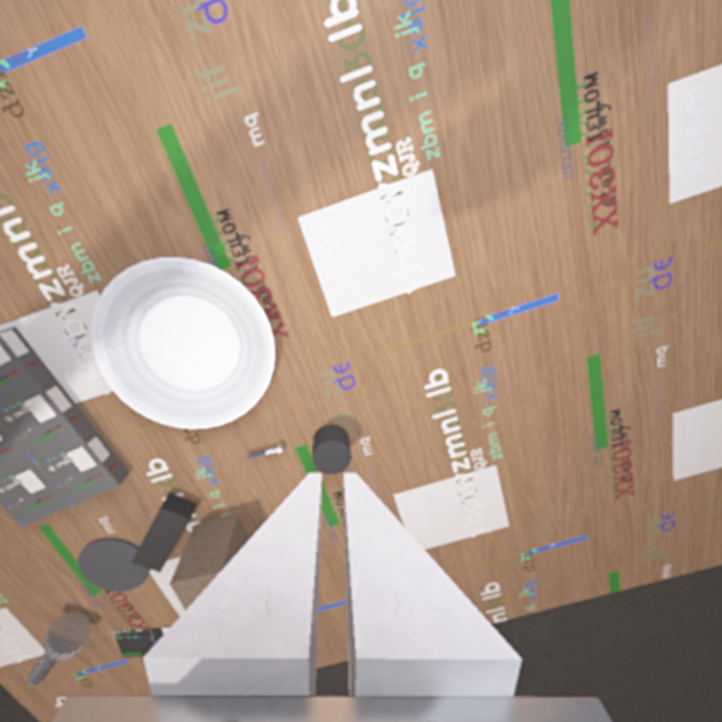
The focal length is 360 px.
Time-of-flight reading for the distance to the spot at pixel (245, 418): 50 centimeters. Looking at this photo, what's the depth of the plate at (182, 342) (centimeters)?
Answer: 44.6
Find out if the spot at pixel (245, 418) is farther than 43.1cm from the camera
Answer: Yes.
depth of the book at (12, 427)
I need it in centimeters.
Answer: 43.6
